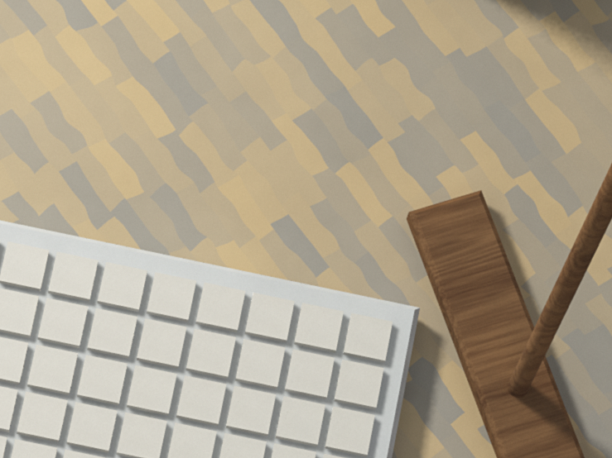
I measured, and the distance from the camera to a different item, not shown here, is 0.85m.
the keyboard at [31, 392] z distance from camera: 1.48m
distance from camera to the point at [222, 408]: 1.49m
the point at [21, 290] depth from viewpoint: 1.5m
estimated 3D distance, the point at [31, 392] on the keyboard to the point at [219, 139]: 0.13m
